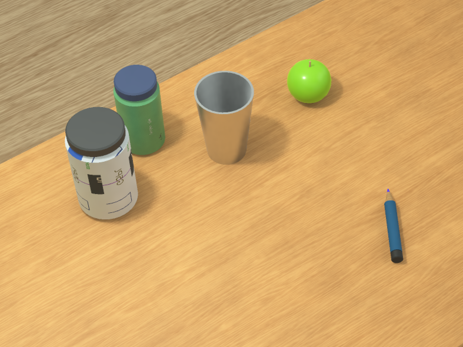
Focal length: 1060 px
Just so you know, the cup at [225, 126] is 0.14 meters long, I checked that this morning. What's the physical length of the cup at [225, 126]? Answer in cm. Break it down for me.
True size ≈ 14.0 cm (from the question)
Answer: 14.0 cm
